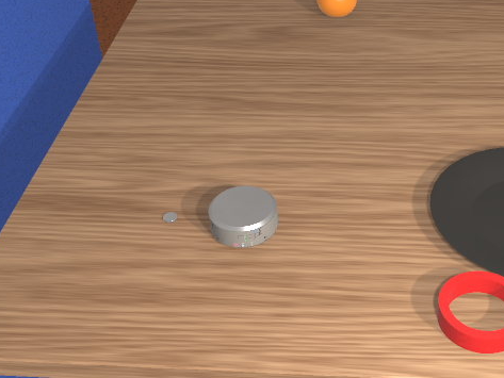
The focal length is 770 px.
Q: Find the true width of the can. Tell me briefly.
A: Around 83mm, I'd say.
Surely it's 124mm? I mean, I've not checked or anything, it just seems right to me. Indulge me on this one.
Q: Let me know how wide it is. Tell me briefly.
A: Somewhere near 83mm.
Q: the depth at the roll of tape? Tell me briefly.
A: I'd say 798mm.
